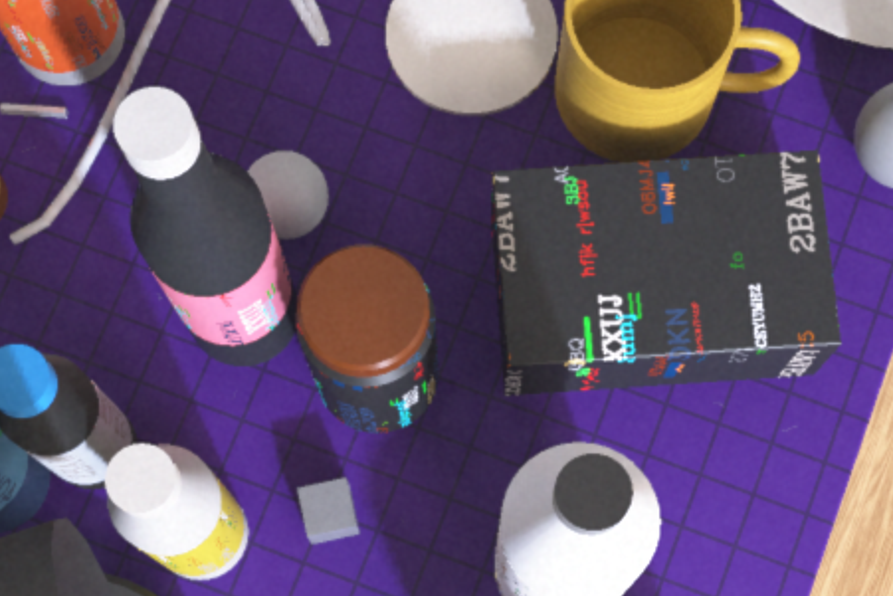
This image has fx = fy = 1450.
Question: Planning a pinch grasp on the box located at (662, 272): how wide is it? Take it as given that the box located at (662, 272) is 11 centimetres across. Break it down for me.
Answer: Physical size ≈ 11.0 cm (as stated)
Answer: 11.0 cm
